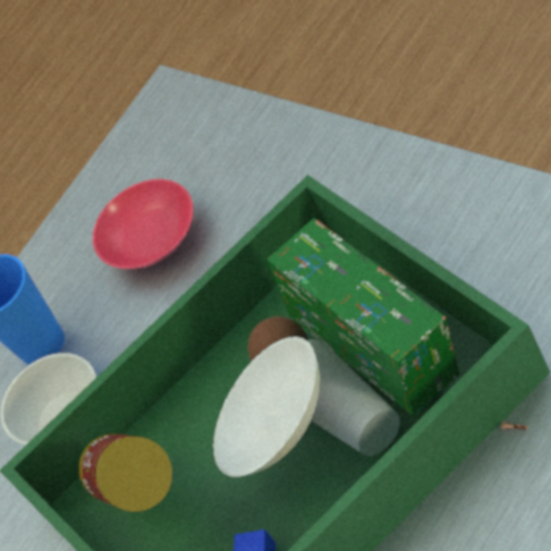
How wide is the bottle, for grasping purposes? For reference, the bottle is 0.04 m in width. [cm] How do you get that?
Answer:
Actual size = 4.0 cm (given)
There's nothing to calculate: the width is 4.0 cm.
